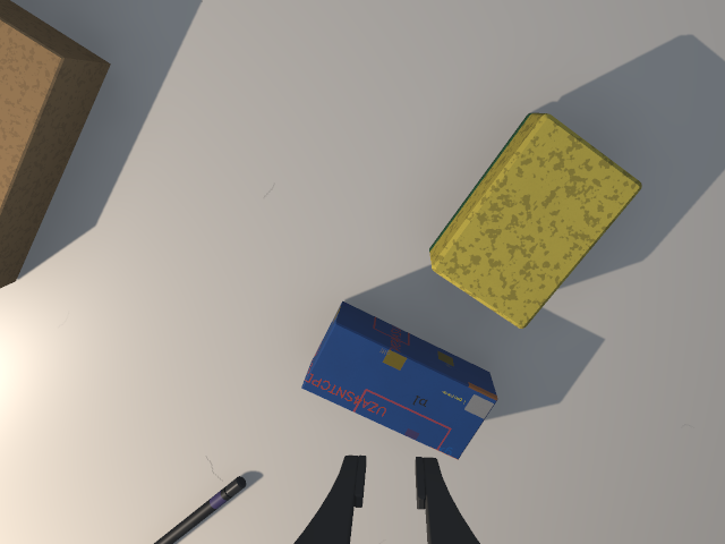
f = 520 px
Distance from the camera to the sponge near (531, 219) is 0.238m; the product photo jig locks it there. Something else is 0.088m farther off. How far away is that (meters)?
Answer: 0.326m
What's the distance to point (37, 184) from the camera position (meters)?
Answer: 0.269m
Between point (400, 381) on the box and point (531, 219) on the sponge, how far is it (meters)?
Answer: 0.106m
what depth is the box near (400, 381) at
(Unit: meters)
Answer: 0.272m
